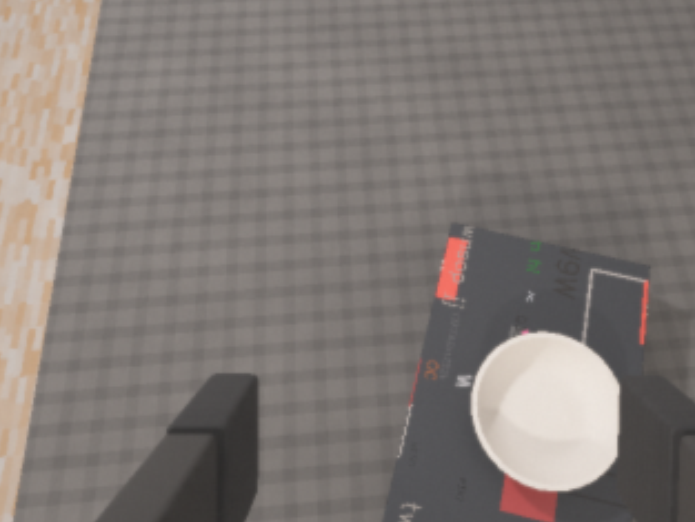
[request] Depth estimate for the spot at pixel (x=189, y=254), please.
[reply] approximately 518 mm
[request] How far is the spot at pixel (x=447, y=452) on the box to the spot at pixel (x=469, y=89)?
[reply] approximately 292 mm
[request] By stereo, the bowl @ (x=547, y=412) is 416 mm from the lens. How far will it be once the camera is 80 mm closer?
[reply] 336 mm
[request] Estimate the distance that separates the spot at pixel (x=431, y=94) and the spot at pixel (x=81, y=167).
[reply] approximately 277 mm
